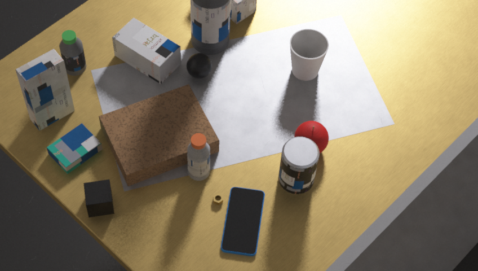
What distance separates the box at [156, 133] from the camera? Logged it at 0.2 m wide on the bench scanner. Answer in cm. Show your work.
Physical size ≈ 20.0 cm (your figure)
Opposite edges: (111, 151), (206, 115)
Size in pixels = √((206 - 111)² + (151 - 115)²) = 102 px
Focal length ≈ 860 px
Distance from the camera = focal length × physical size / size in pixels = 860 × 20.0 / 102 = 168.6 cm
